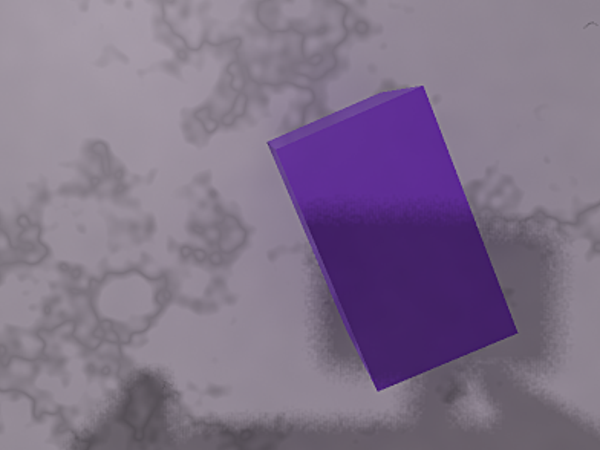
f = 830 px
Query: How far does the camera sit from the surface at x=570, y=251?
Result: 10.7in
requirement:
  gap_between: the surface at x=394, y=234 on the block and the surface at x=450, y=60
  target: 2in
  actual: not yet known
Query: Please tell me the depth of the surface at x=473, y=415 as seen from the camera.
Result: 10.9in
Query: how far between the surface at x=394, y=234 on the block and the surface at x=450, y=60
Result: 3.2in
